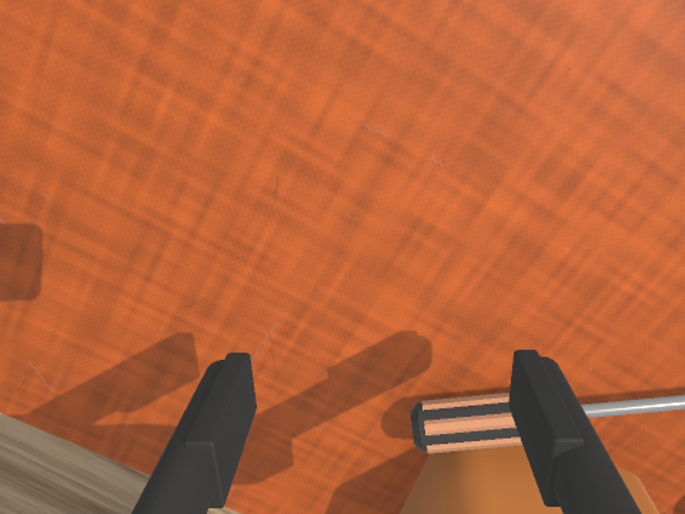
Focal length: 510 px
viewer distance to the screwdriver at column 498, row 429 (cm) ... 19.4
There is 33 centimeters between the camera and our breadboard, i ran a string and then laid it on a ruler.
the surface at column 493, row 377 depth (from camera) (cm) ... 20.8
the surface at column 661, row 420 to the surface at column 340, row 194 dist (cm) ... 16.7
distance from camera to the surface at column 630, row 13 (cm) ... 15.1
